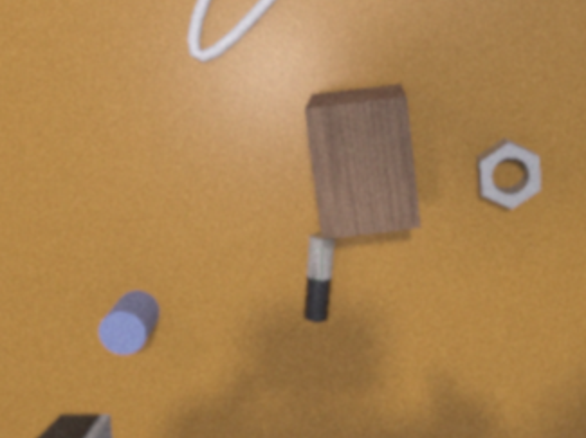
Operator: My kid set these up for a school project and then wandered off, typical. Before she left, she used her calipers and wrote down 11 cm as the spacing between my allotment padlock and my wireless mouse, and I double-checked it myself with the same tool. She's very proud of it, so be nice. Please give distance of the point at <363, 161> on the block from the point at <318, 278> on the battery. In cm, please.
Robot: 9.3 cm
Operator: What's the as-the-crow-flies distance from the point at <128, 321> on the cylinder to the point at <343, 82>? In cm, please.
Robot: 17.6 cm
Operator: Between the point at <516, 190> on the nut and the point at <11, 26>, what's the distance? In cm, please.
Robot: 28.7 cm
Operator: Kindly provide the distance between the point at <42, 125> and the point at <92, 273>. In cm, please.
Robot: 8.8 cm
